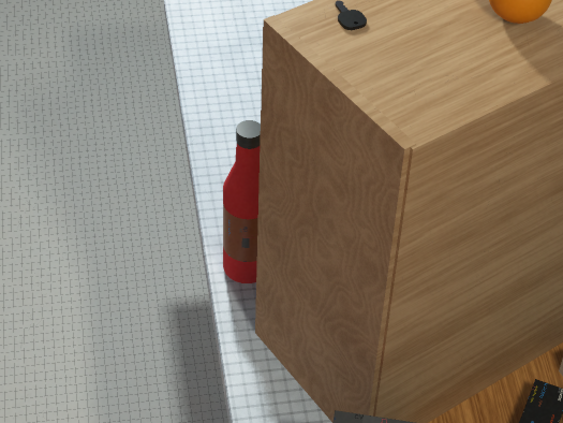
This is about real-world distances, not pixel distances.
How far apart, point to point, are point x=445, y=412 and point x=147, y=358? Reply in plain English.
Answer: Taking depth into account, point x=445, y=412 and point x=147, y=358 are 1.06 meters apart.
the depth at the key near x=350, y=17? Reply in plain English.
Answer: The distance between the lens and the key near x=350, y=17 is 1.23 meters.
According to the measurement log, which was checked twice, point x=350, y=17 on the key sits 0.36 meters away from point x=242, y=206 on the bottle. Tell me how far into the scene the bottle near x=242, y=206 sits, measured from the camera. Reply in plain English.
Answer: The camera sees the bottle near x=242, y=206 at a depth of 1.53 meters.
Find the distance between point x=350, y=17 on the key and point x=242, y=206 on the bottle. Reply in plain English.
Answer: In the real scene, point x=350, y=17 on the key and point x=242, y=206 on the bottle are separated by 0.36 meters, point to point.
